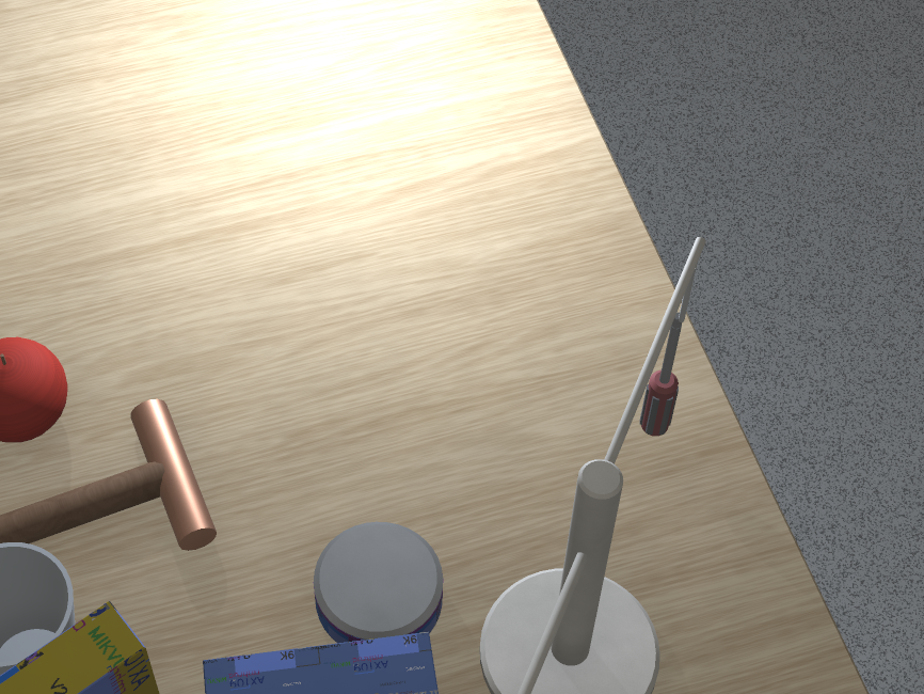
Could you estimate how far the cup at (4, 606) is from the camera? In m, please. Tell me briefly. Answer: Roughly 1.139 m from the viewpoint.
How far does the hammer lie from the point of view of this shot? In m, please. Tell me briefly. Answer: Somewhere near 1.192 m.
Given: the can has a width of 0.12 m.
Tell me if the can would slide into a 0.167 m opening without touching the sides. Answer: yes
